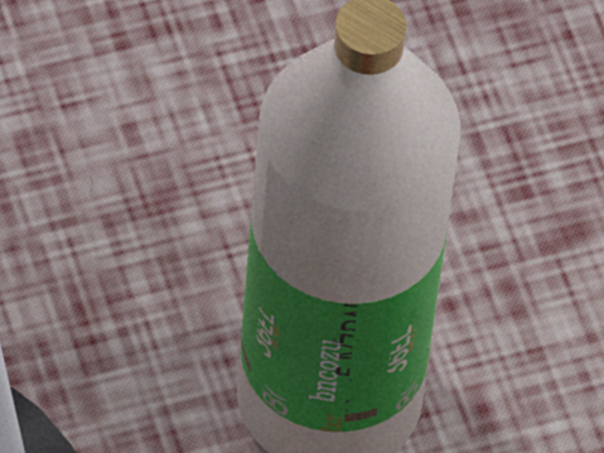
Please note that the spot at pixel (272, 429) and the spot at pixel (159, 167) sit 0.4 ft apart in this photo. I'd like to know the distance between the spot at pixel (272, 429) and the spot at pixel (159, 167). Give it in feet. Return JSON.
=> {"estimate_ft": 0.4}
